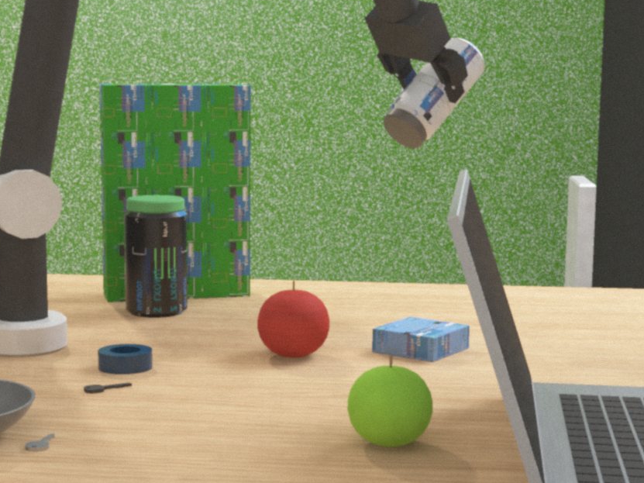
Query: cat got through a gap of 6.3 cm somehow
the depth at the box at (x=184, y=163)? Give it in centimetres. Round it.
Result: 163 cm
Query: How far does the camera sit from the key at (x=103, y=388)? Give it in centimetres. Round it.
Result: 119 cm
